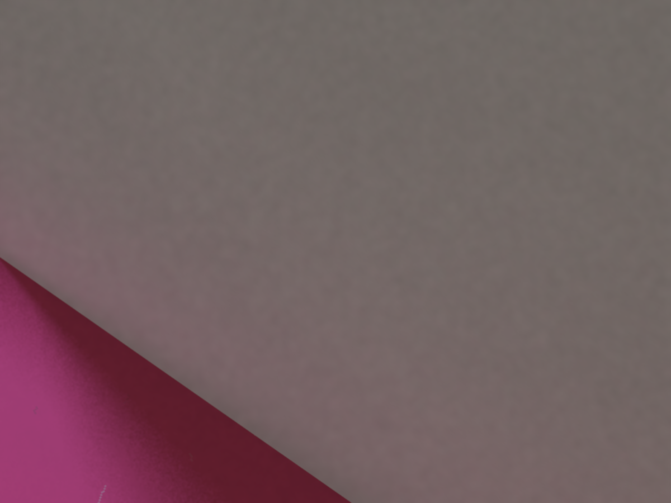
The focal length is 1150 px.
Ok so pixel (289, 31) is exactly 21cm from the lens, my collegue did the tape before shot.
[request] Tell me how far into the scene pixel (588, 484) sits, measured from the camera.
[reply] 26.3cm
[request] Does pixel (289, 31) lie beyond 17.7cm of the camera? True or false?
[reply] True
